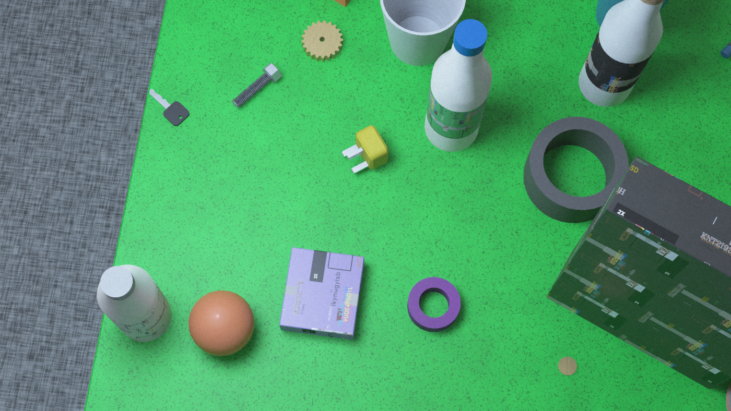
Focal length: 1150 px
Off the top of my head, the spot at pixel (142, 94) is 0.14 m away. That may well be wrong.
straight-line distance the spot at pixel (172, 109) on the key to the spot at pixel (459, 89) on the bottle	0.344 m.
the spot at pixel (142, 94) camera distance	2.217 m.
